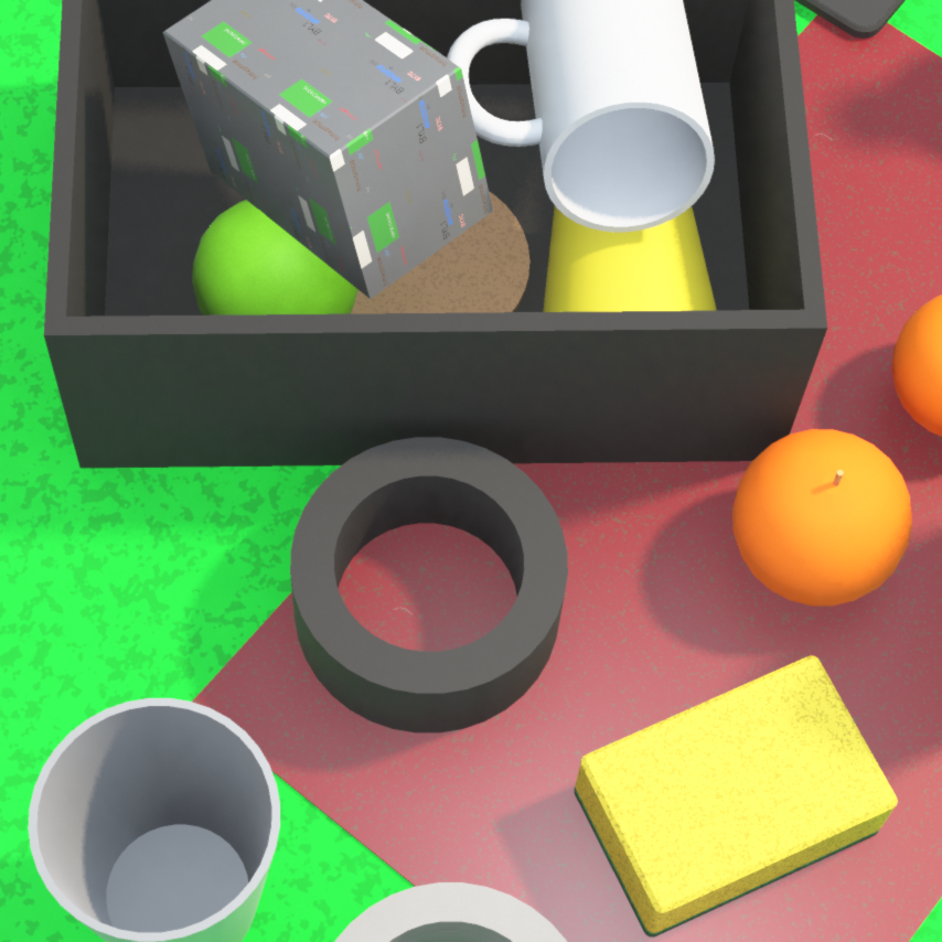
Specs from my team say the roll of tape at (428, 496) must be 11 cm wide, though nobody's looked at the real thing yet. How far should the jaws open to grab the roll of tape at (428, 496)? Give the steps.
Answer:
Distance from the camera ≈ 94.1 cm
Edges: (291, 585), (565, 585)
Size in pixels = 565 - 291 = 274 px
Focal length ≈ 2370 px
Actual size = distance from the camera · size in pixels / focal length = 94.1 · 274 / 2370 = 10.9 cm
